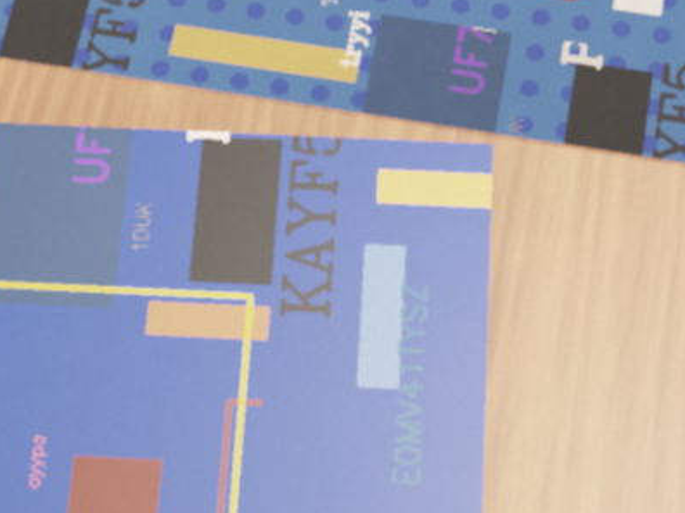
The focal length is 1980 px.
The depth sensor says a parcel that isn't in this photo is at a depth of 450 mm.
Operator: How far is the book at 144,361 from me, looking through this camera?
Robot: 487 mm
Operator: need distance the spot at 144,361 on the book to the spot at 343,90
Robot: 781 mm
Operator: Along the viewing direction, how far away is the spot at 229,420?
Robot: 481 mm
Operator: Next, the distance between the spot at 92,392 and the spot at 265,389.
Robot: 42 mm
